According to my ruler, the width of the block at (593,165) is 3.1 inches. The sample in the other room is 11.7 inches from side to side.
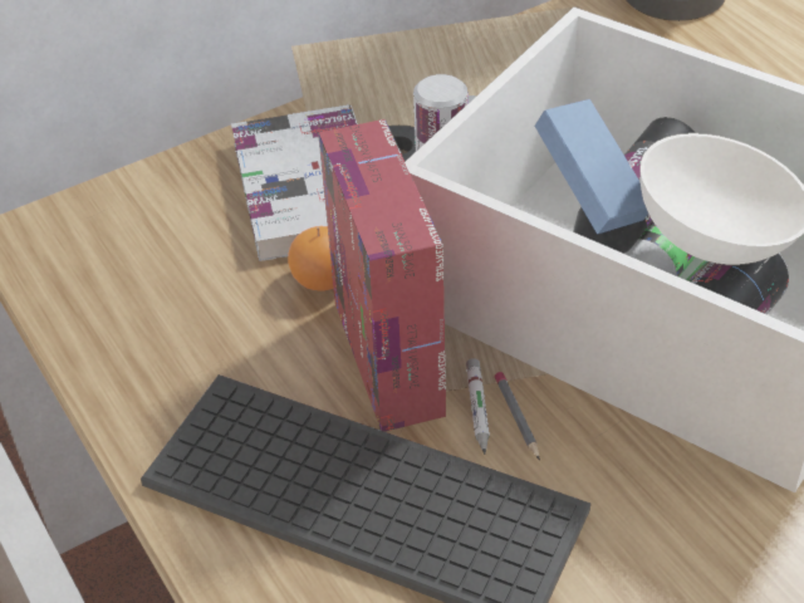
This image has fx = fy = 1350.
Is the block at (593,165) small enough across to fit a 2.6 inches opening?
No
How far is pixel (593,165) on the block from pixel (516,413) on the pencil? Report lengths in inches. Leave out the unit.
12.6
